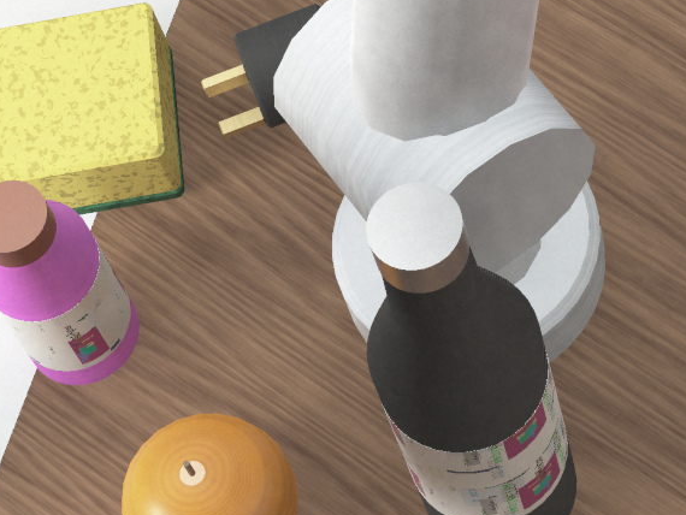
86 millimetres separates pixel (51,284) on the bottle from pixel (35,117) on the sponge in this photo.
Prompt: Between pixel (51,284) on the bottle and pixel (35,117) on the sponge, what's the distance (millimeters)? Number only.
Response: 86

